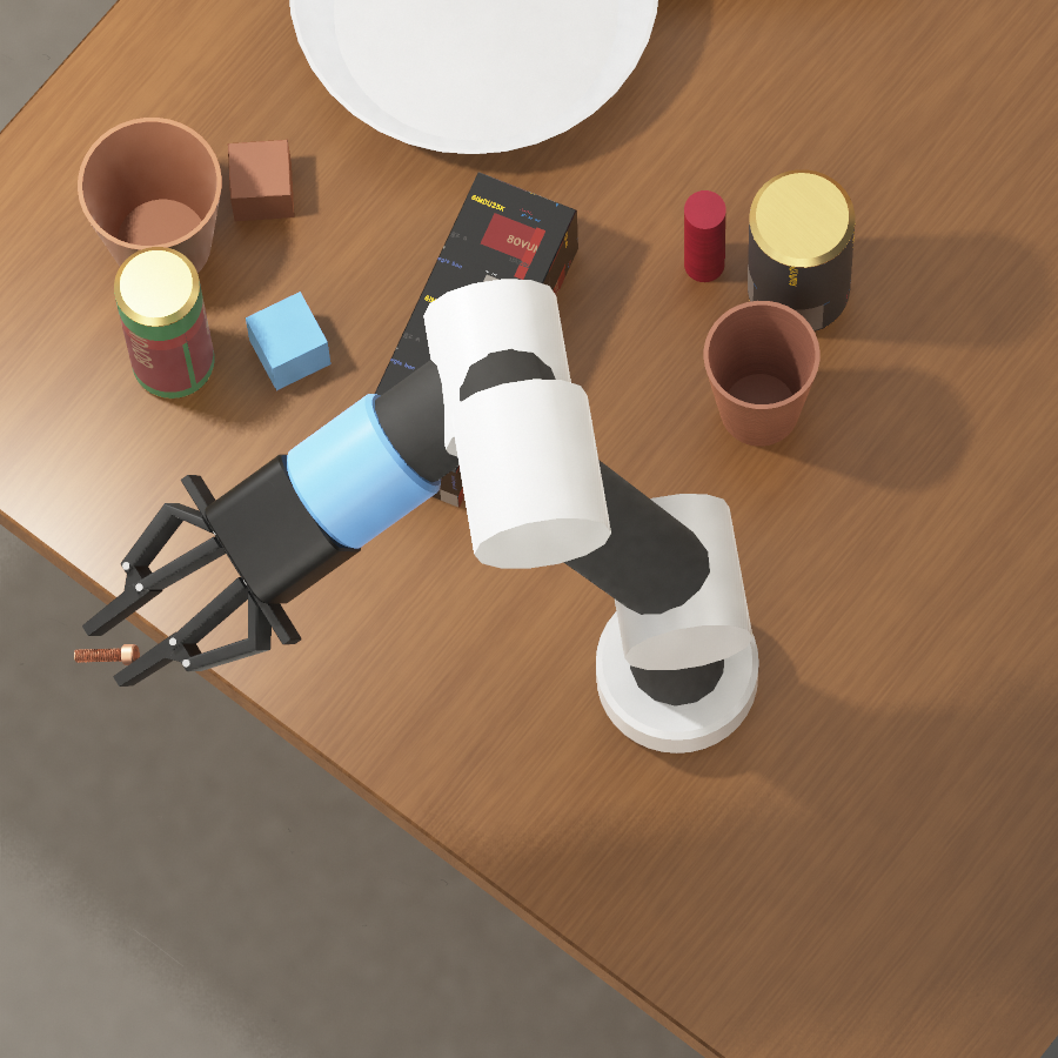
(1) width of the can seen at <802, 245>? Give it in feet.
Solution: 0.2 feet
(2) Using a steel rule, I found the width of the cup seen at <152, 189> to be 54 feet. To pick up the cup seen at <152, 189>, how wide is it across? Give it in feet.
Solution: 54 feet can't be right. It looks like about 0.3 feet.
